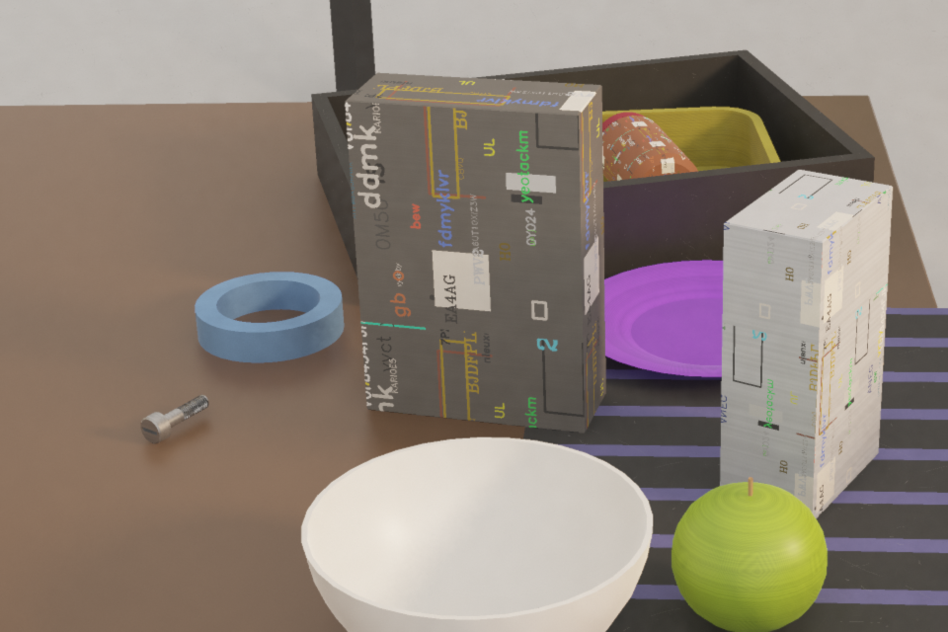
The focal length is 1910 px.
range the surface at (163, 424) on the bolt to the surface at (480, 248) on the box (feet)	0.8
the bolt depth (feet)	4.1
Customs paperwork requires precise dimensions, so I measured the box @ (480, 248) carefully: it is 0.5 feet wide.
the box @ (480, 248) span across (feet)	0.5
